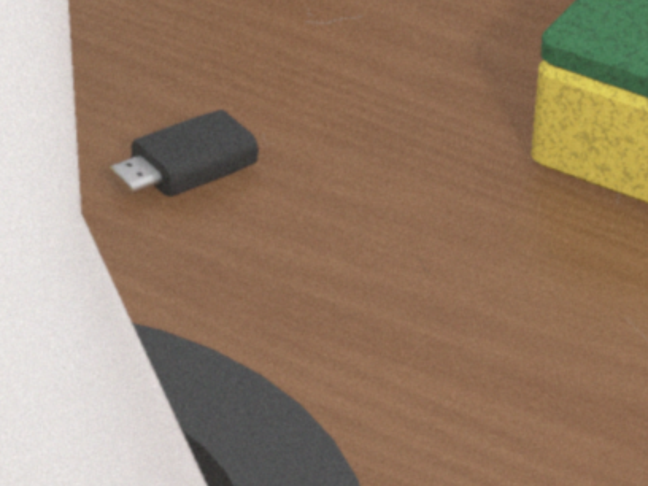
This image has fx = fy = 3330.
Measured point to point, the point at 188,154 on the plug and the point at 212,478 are 10.8 cm apart.
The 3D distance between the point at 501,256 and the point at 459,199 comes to 1.9 cm.
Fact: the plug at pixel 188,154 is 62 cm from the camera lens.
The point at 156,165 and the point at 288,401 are 9.5 cm apart.
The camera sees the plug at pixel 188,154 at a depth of 62 cm.
